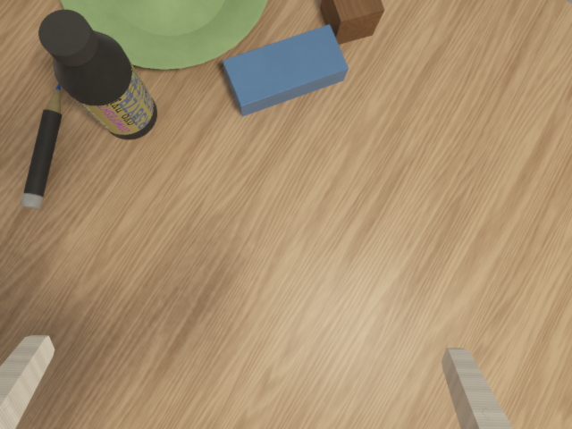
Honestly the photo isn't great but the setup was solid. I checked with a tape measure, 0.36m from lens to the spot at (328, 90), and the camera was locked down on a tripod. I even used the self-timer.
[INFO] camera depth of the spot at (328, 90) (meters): 0.36
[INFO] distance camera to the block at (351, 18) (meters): 0.33
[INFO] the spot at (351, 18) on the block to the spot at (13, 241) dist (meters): 0.31
